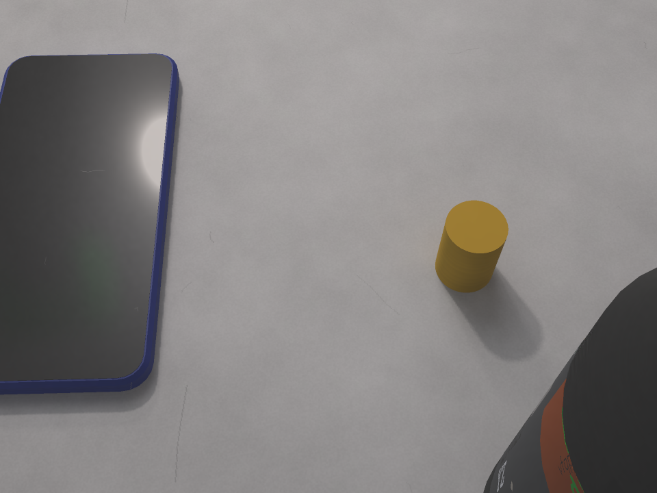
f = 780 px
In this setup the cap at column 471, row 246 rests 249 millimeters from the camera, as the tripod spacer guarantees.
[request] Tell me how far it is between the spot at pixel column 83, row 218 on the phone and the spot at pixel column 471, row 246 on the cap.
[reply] Approximately 135 millimeters.
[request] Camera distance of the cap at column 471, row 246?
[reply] 249 millimeters.
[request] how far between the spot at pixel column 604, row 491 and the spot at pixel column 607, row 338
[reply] Approximately 27 millimeters.
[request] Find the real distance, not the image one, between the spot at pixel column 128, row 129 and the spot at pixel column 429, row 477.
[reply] Approximately 168 millimeters.
